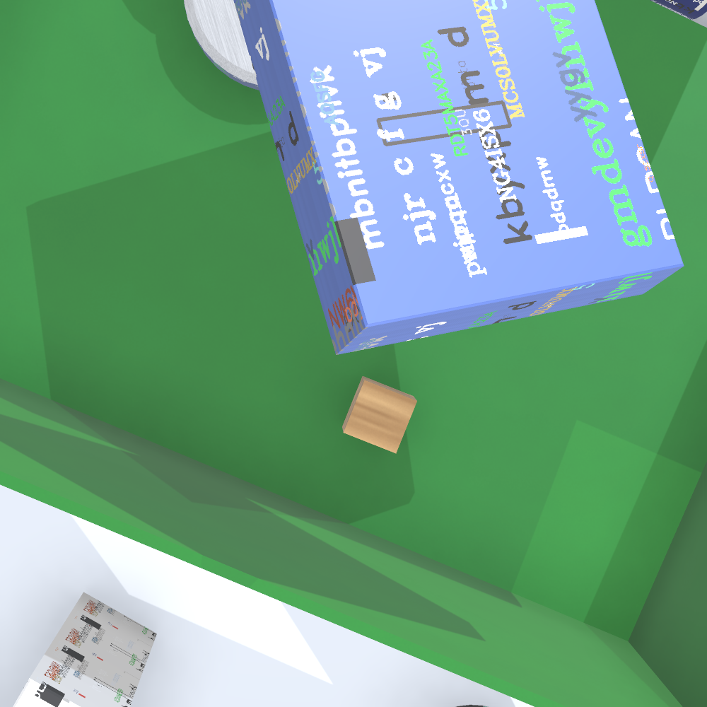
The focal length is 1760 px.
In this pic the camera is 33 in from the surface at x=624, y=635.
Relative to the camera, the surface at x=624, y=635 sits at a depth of 33 in.
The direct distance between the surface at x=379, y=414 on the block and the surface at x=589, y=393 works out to 4 in.
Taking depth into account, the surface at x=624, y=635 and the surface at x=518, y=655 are 7 in apart.
